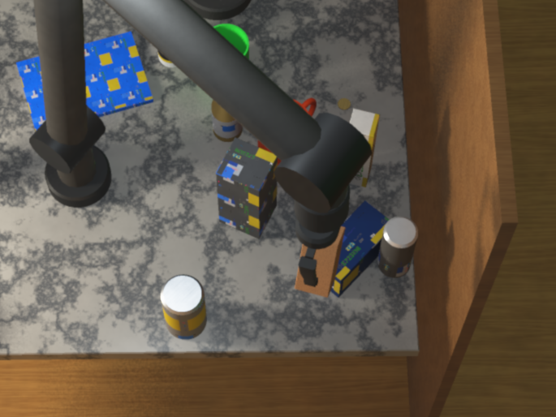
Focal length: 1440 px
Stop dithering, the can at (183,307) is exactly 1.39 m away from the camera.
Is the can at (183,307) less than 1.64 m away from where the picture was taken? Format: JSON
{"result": true}
